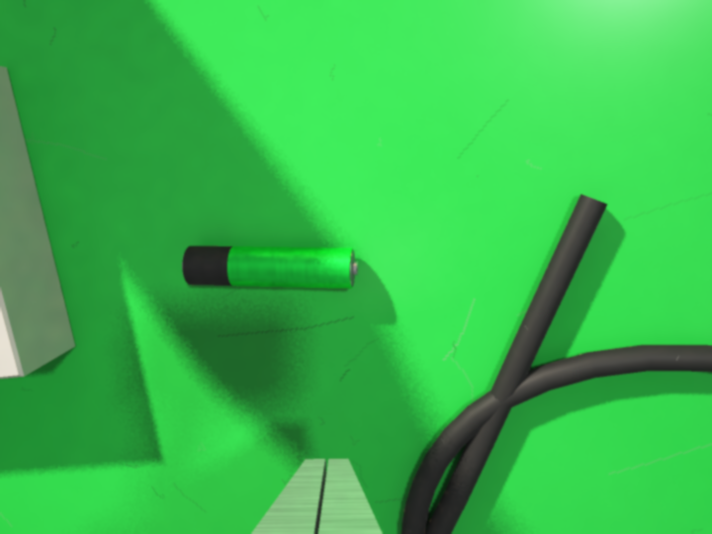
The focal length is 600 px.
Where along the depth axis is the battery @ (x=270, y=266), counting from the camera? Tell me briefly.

Around 6 inches.

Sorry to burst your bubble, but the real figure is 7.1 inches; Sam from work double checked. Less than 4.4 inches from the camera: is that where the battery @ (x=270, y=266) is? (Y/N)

N.

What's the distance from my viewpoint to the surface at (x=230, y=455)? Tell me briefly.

Depth: 8.2 inches.

